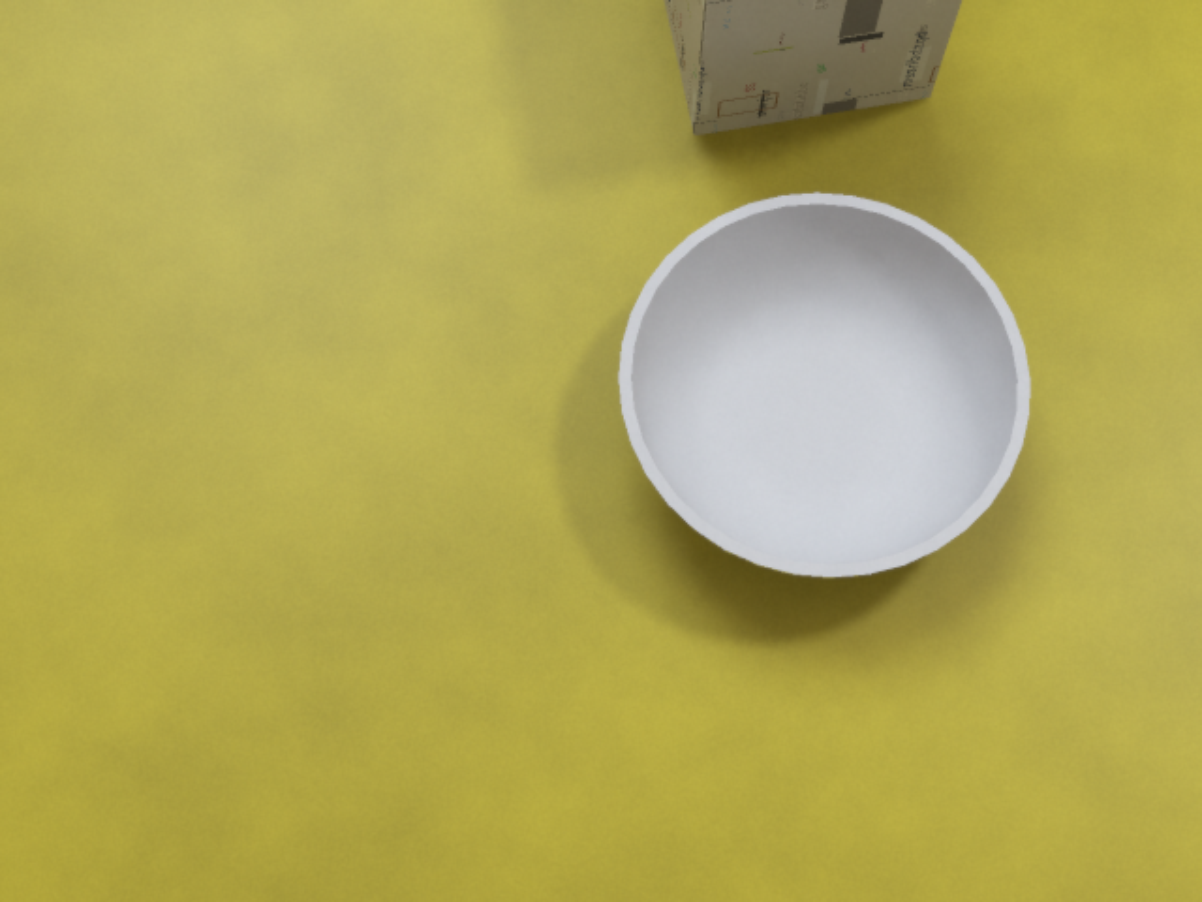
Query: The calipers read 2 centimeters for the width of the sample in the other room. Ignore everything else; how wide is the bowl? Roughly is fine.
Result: 10 centimeters.
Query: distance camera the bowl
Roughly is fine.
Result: 47 centimeters.
